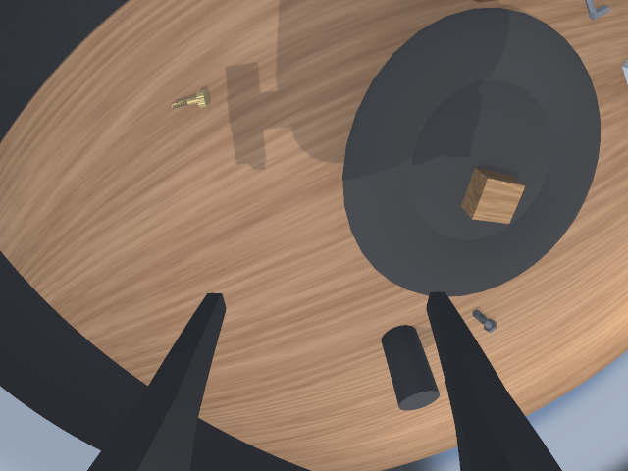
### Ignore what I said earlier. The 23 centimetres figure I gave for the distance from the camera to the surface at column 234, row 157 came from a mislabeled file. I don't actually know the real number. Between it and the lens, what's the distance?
18 centimetres

